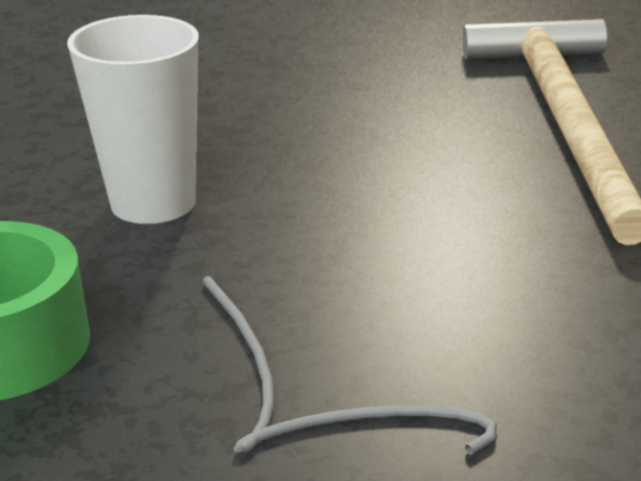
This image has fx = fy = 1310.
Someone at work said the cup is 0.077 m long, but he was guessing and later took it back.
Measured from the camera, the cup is 0.756 m away.
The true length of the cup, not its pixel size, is 0.124 m.
